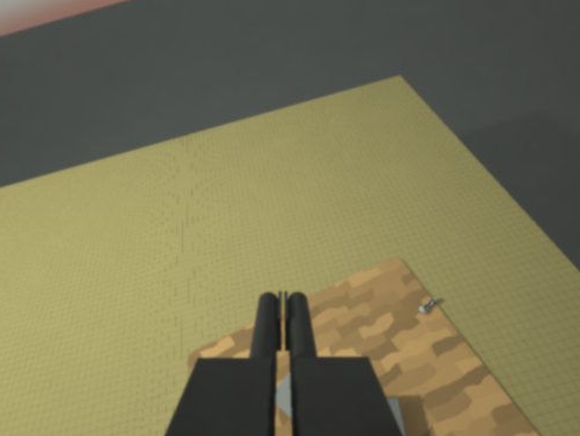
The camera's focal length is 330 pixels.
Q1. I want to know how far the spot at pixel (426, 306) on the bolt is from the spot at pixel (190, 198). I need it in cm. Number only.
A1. 40.2

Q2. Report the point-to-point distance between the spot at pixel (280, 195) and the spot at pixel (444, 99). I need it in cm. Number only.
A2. 139.8

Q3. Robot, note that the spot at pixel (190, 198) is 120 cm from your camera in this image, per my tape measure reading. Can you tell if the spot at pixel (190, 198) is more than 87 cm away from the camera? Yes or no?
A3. yes

